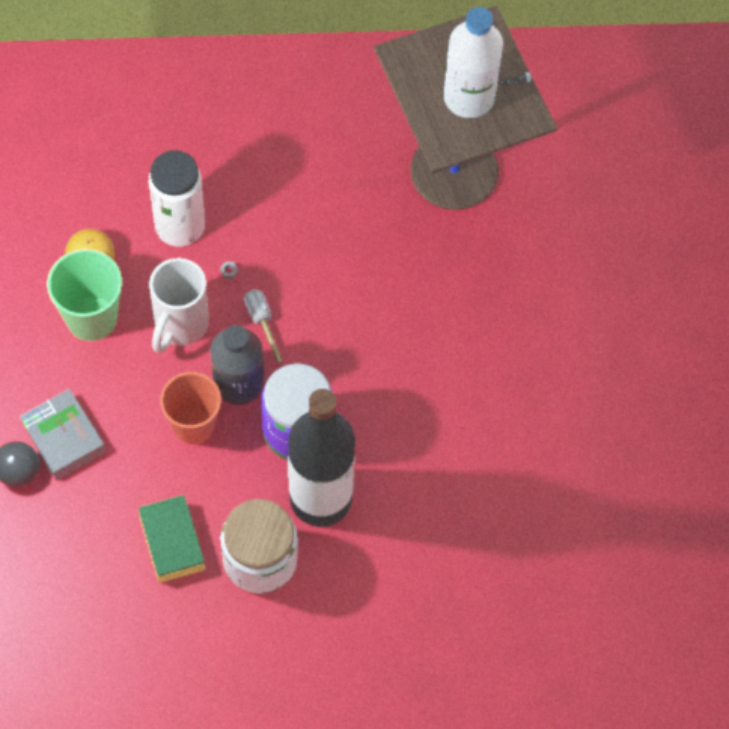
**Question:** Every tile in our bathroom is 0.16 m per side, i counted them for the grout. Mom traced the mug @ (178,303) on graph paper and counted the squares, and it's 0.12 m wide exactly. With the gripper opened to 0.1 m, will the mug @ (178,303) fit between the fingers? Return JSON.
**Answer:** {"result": false}

